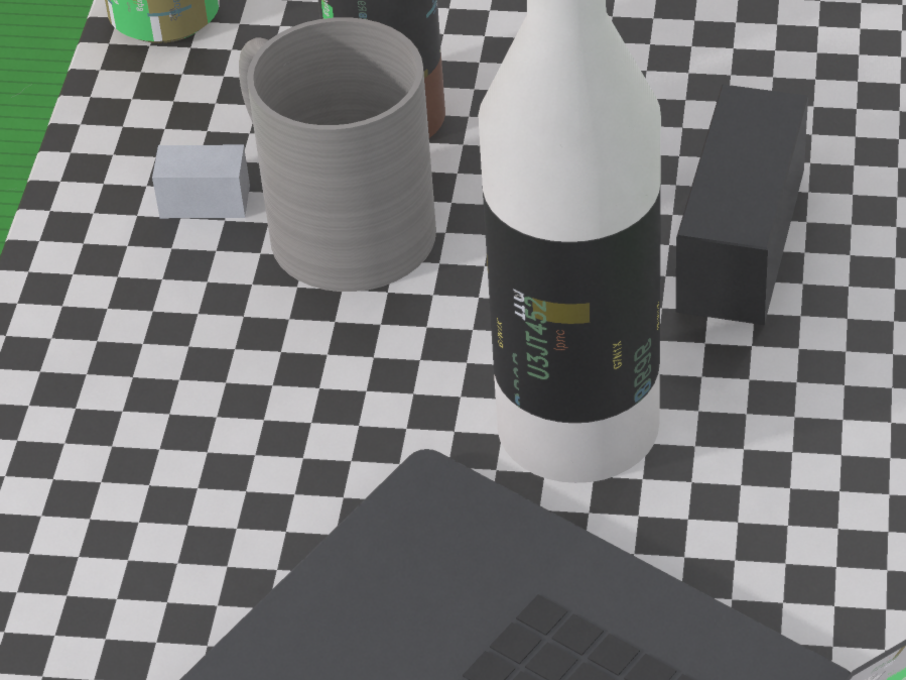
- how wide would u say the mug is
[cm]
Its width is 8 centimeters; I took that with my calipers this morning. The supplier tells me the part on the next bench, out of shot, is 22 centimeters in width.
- 8 centimeters
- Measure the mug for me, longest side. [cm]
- 13 centimeters
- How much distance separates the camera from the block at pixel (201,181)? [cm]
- 127 centimeters
